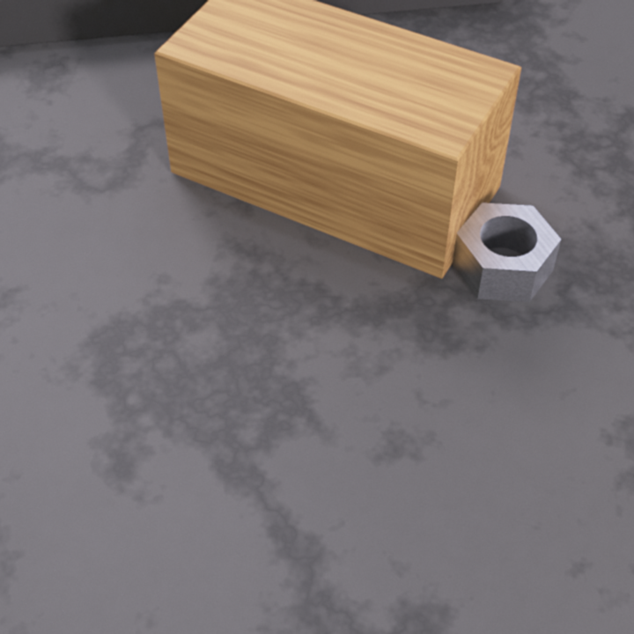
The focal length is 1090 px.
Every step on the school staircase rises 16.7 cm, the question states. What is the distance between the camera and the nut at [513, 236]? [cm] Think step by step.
Actual span ≈ 2.9 cm
Opposite edges: (454, 249), (556, 255)
Apparent span = √((556 - 454)² + (255 - 249)²) = 102 px
Distance = focal length × actual span / apparent span = 1090 × 2.9 / 102 = 31.0 cm
